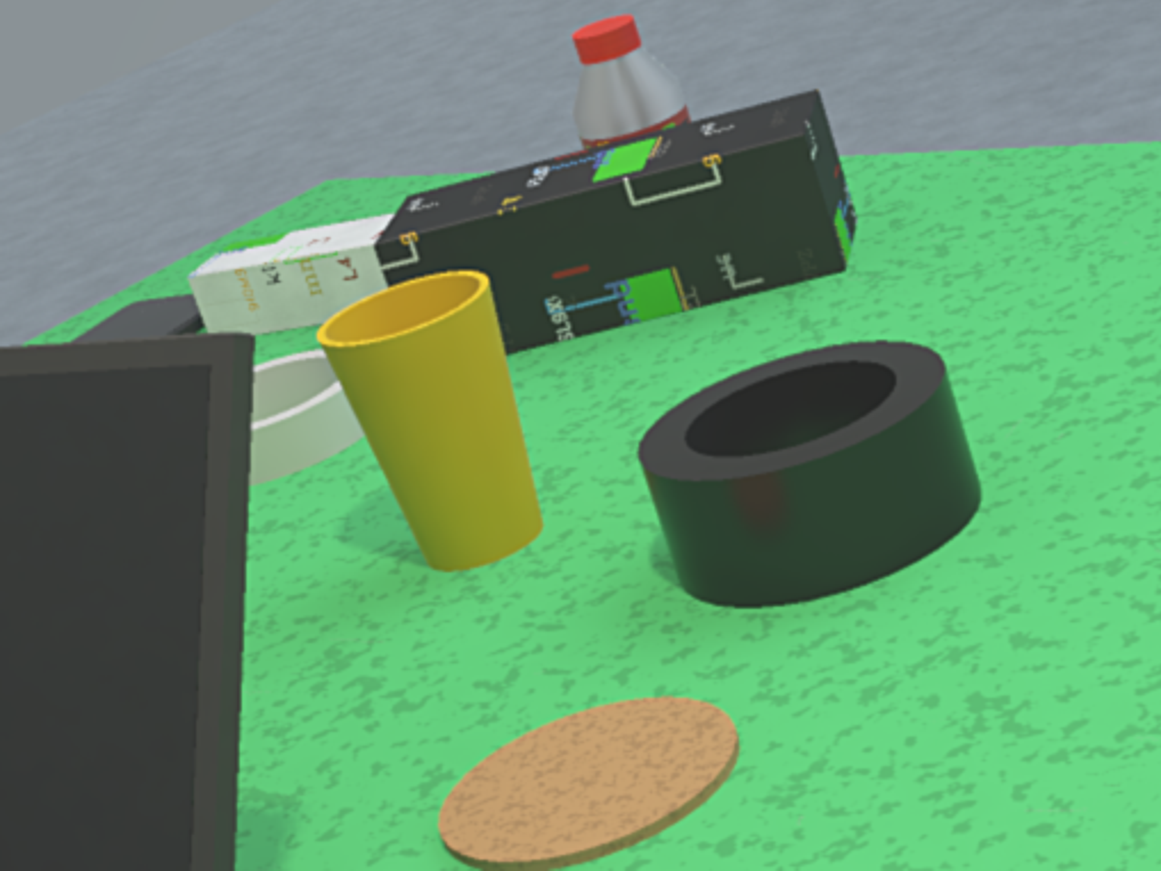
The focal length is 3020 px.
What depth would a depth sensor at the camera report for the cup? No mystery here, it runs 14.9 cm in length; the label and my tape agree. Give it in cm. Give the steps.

Physical size = 14.9 cm (given)
Edge pixels: (395, 286), (488, 565)
Size in the image = √((488 − 395)² + (565 − 286)²) = 294 px
Depth = focal length × physical size / size in the image = 3020 × 14.9 / 294 = 153.1 cm
